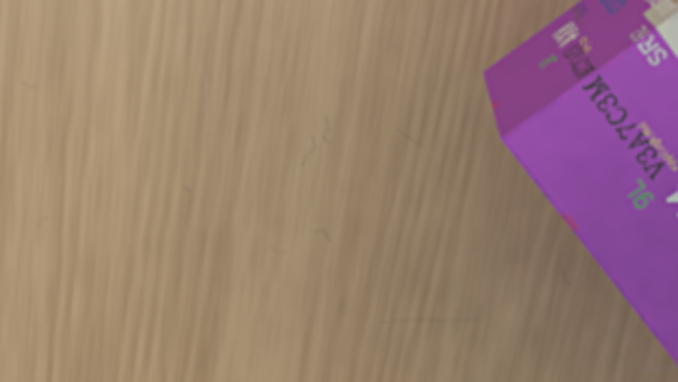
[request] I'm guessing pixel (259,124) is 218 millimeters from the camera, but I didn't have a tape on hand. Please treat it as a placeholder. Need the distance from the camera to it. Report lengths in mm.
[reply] 302
